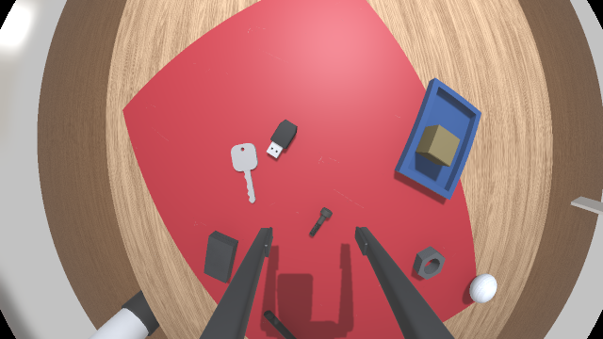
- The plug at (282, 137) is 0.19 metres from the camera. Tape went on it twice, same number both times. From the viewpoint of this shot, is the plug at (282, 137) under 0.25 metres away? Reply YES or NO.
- YES
